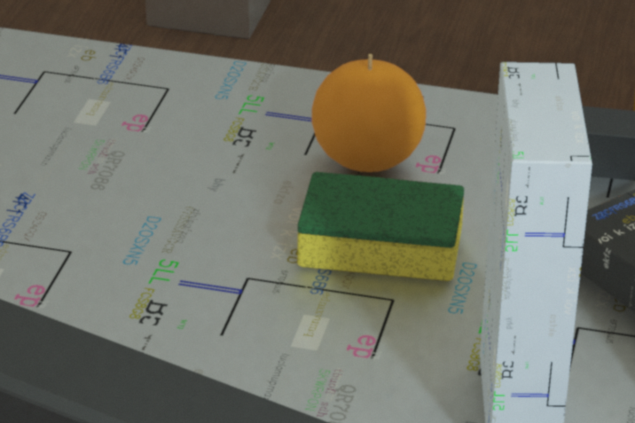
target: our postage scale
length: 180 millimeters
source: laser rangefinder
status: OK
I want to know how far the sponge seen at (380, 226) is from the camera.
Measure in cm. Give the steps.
Real span ≈ 9.7 cm
Edges: (299, 218), (460, 233)
Span in pixels = √((460 − 299)² + (233 − 218)²) = 162 px
Focal length ≈ 1940 px
Depth = focal length × real span ÷ span in pixels = 1940 × 9.7 ÷ 162 = 116.2 cm
